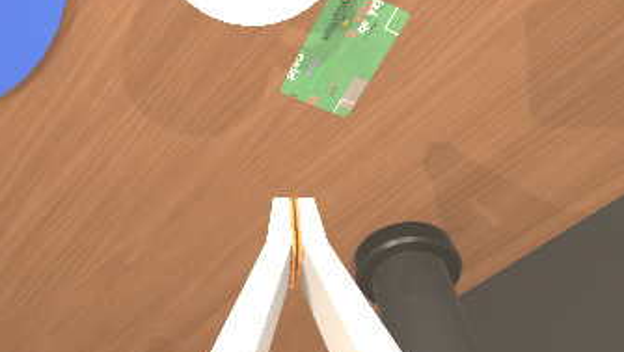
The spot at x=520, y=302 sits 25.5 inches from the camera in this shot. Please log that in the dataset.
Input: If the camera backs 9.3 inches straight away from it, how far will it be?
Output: 34.8 inches
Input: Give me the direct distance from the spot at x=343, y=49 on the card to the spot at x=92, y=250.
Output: around 10.9 inches
